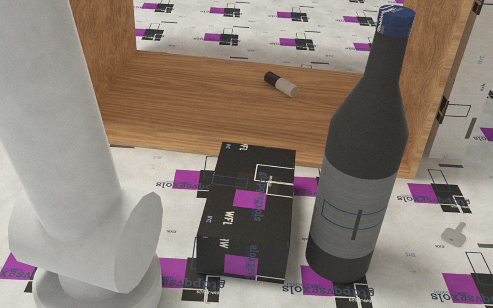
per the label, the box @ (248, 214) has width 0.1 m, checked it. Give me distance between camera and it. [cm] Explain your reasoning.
True size = 10.0 cm (from the question)
Endpoints: (204, 206), (291, 217)
Size in the image = sqrt((291 - 204)^2 + (217 - 206)^2) = 88 px
Focal length ≈ 500 px
Depth = focal length * true size / size in the image = 500 * 10.0 / 88 = 56.8 cm
